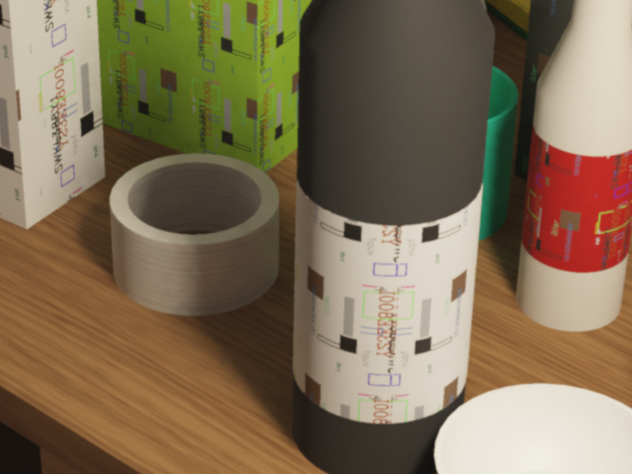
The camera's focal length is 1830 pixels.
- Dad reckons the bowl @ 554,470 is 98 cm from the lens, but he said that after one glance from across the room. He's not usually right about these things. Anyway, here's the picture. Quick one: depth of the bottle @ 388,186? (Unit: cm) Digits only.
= 81.4
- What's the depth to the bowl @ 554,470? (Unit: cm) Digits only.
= 91.8
